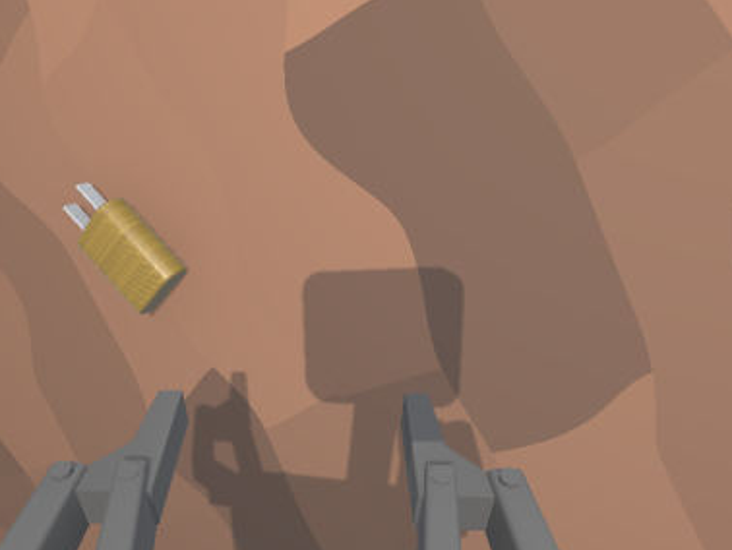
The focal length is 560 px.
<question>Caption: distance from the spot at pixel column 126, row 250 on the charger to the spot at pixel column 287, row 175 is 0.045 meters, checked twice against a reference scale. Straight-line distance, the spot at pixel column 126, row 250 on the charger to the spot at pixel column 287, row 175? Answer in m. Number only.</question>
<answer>0.045</answer>
